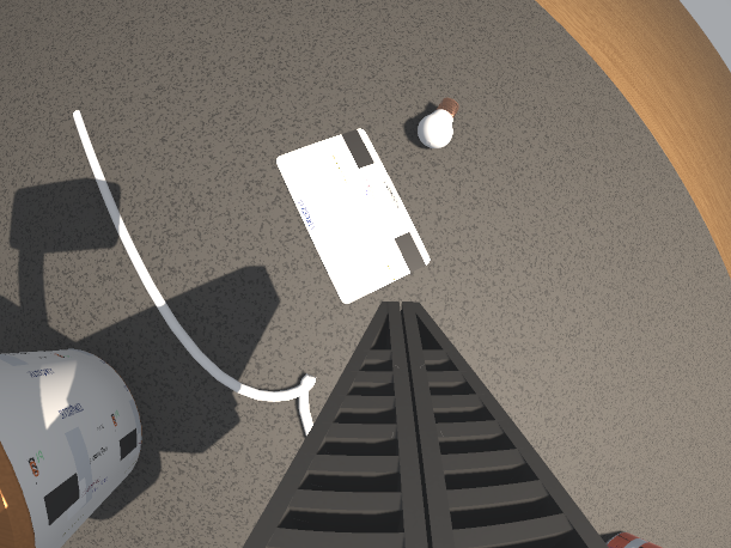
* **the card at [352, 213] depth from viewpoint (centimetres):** 19
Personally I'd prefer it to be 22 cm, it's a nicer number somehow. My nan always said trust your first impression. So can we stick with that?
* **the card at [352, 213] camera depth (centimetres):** 19
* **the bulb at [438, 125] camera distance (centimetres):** 19
